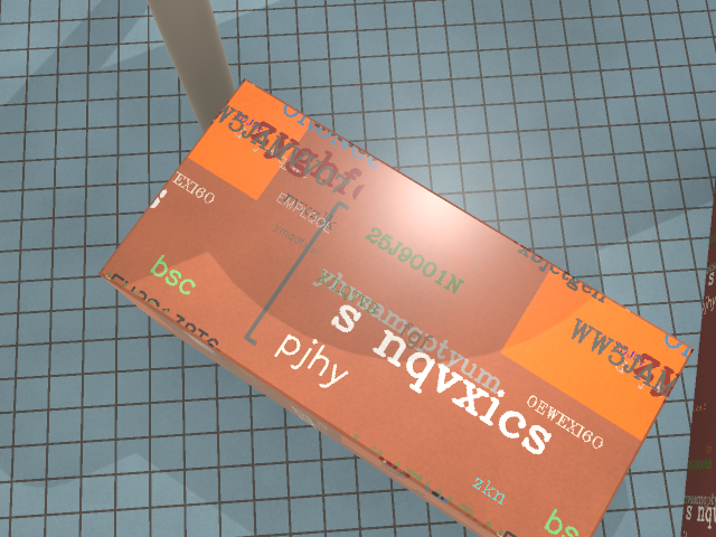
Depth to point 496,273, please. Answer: 20.3 cm
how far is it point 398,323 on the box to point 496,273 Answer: 2.7 cm
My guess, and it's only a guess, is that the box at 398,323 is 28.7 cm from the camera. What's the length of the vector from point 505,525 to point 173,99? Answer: 18.8 cm
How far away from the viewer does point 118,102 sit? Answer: 29.2 cm
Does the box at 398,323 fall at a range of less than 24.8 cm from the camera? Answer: yes
